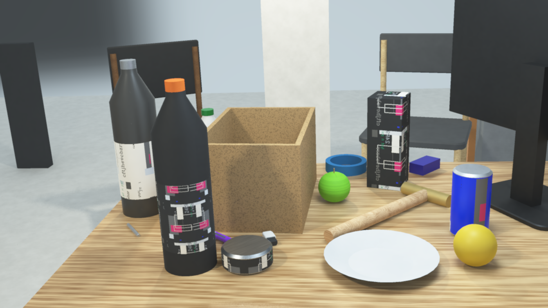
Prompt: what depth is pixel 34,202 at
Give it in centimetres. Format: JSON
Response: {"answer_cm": 319.1}

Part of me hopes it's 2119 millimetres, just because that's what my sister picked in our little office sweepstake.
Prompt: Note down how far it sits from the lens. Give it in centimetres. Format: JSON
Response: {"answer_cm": 319.1}

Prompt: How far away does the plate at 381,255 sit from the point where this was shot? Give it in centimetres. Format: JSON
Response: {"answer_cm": 98}

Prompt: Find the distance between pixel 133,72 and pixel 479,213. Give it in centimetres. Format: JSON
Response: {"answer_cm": 68.4}

